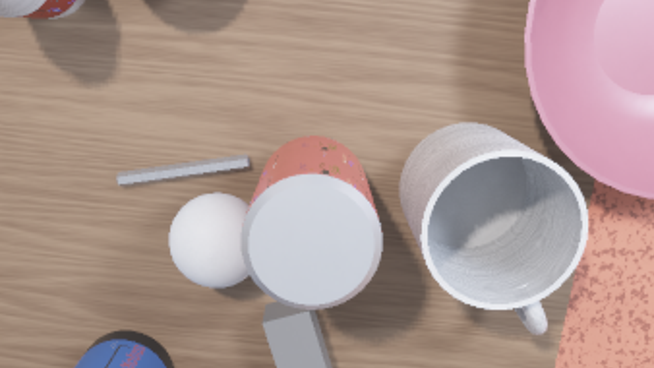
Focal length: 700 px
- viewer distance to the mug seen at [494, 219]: 441 millimetres
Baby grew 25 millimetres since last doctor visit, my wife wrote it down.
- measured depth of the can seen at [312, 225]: 318 millimetres
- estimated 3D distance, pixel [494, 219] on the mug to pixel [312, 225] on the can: 166 millimetres
